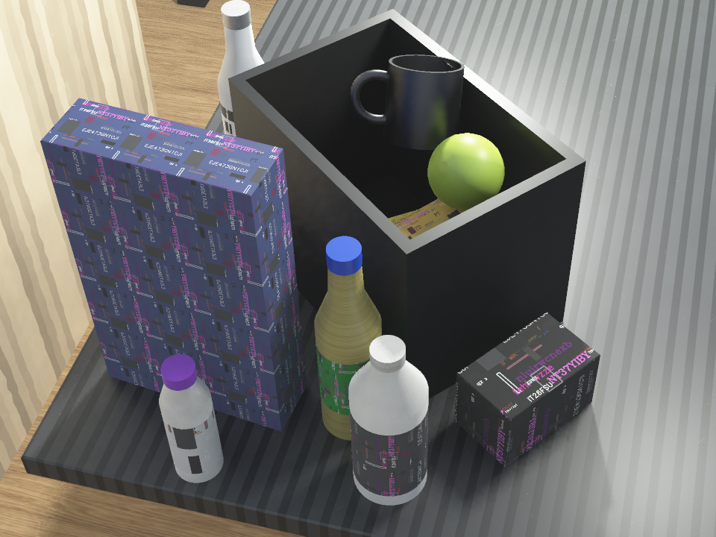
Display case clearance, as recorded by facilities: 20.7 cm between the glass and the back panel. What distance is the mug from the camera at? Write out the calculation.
Real size ≈ 10.9 cm
Endpoints: (349, 95), (460, 106)
Apparent size = √((460 - 349)² + (106 - 95)²) = 112 px
Focal length ≈ 1180 px
Distance from the camera = focal length · real size / apparent size = 1180 · 10.9 / 112 = 114.8 cm
